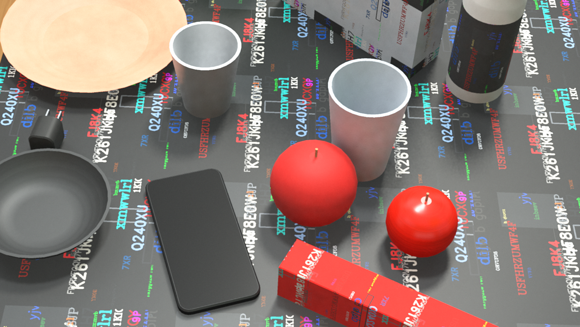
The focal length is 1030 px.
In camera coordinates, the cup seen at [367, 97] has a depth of 102 cm.
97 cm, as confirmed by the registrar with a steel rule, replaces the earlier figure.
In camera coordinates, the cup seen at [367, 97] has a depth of 97 cm.
